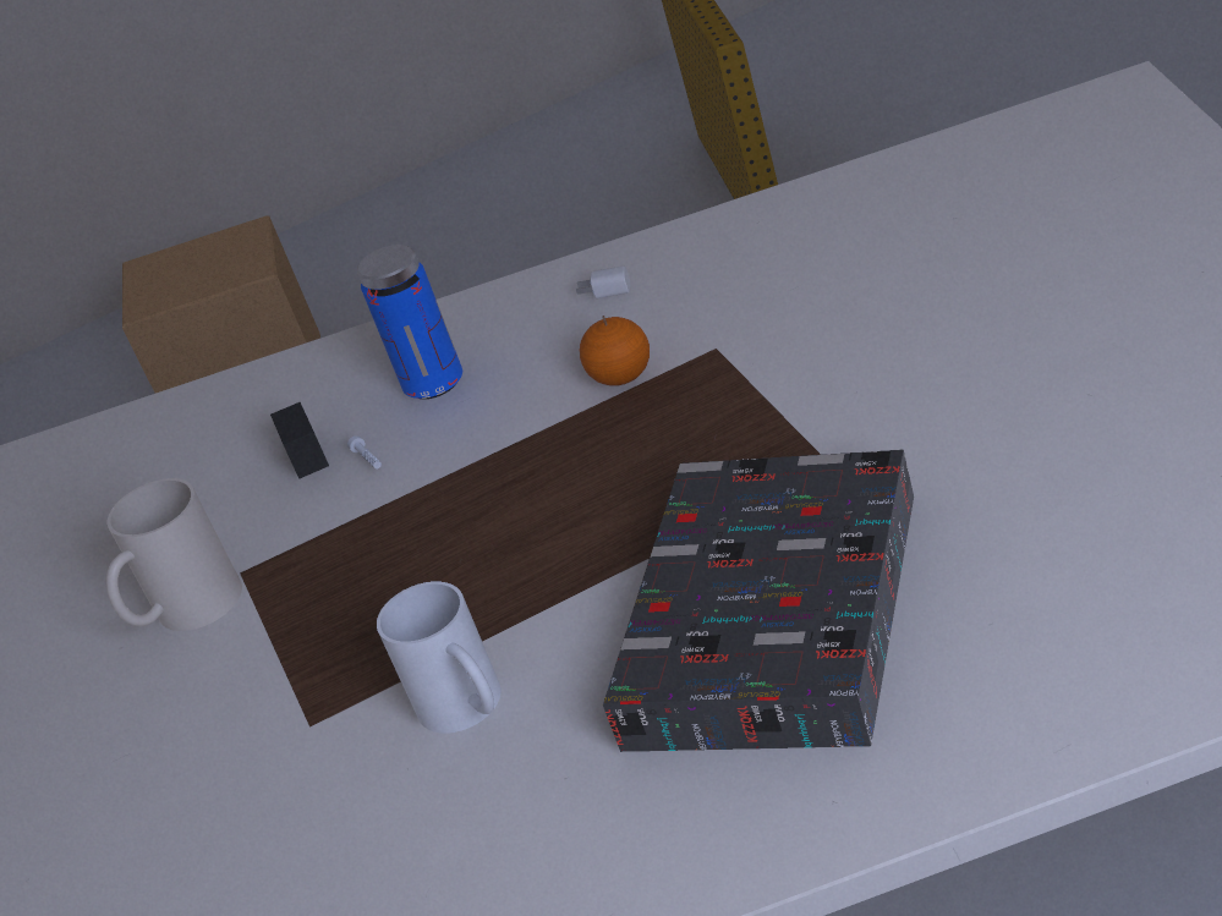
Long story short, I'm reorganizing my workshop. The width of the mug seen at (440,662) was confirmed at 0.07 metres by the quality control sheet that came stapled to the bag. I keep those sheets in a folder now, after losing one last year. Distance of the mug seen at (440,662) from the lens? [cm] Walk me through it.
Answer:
True size ~ 7.0 cm (from the question)
Edges: (399, 675), (479, 638)
Apparent size = sqrt((479 - 399)**2 + (675 - 638)**2) = 88 px
Focal length ~ 1960 px
Distance from the camera = focal length * true size / apparent size = 1960 * 7.0 / 88 = 155.9 cm
